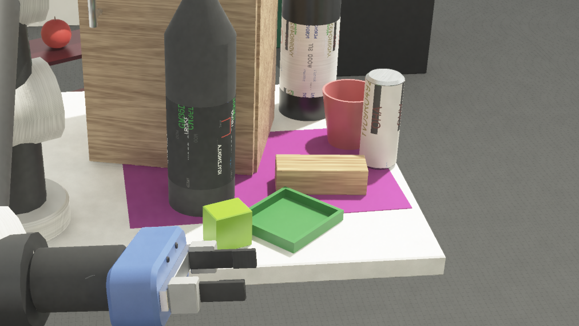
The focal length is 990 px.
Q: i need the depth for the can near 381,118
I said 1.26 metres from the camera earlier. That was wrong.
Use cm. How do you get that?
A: Actual size ≈ 5.1 cm
Opposite edges: (362, 117), (400, 121)
Size in the image = √((400 − 362)² + (121 − 117)²) = 38 px
Distance = focal length × actual size / size in the image = 990 × 5.1 / 38 = 132.9 cm
